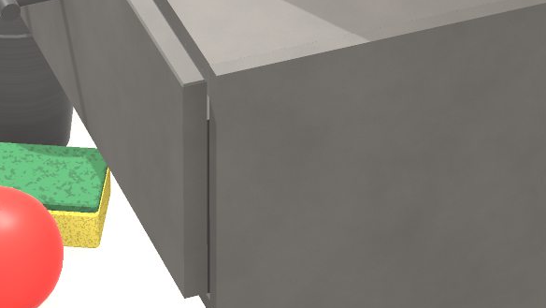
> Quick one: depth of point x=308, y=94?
1.3 m.
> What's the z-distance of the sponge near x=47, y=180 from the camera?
1.6 m.
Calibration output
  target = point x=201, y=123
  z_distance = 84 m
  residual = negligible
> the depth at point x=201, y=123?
It looks closer to 1.3 m, so I'd double-check that 84 m.
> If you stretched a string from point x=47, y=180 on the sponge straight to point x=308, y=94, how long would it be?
0.3 m.
